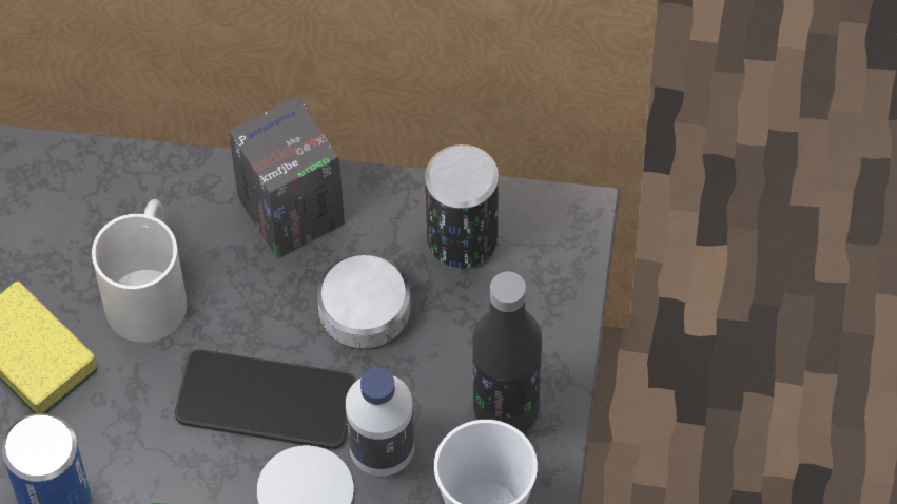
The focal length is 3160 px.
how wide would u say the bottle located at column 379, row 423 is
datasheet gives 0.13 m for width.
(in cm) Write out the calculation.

Actual span = 13.0 cm, as given
Answer: 13.0 cm
